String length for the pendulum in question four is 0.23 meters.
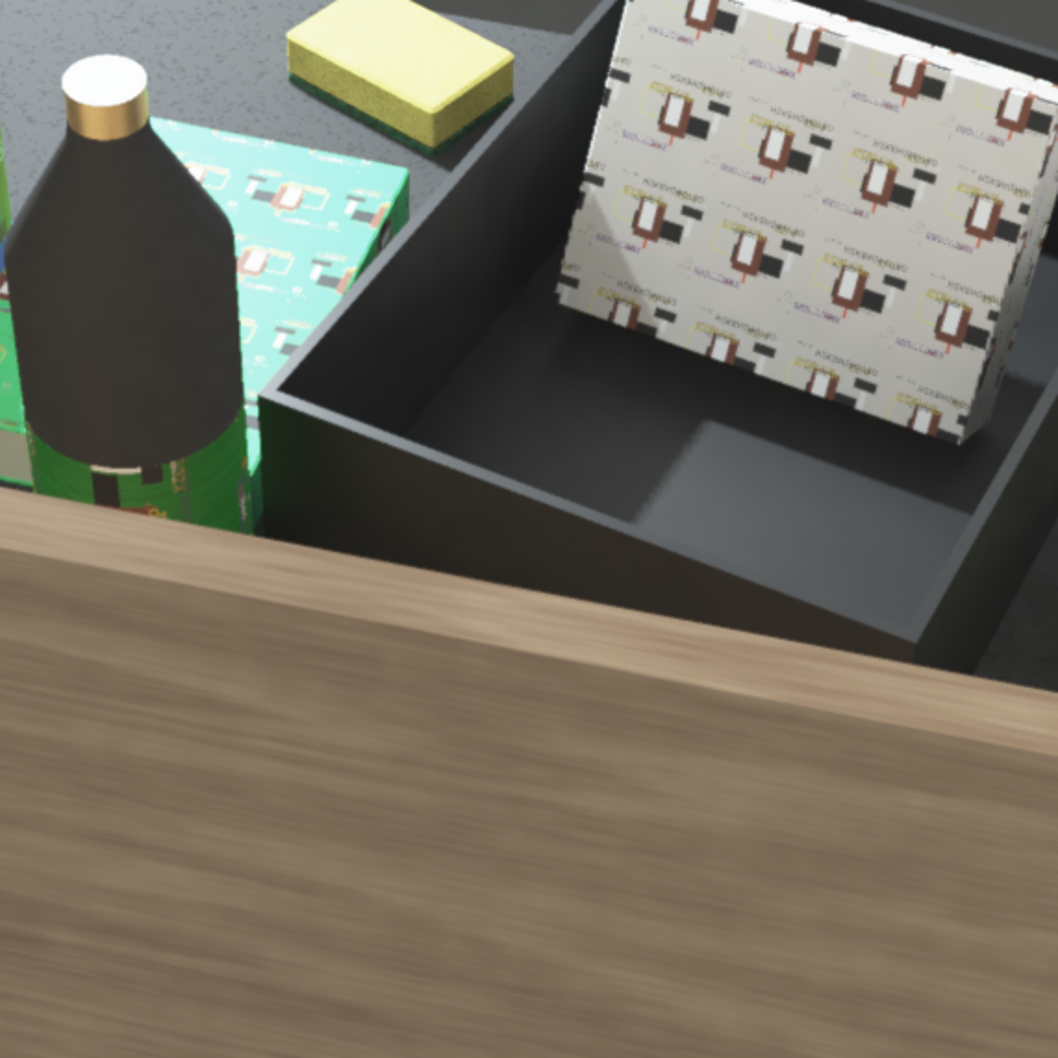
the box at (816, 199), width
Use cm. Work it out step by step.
Distance from the camera ~ 139.1 cm
Opposite edges: (595, 134), (1033, 273)
Size in pixels = sqrt((1033 - 595)**2 + (273 - 134)**2) = 460 px
Focal length ~ 2950 px
Physical size = distance from the camera * size in pixels / focal length = 139.1 * 460 / 2950 = 21.7 cm
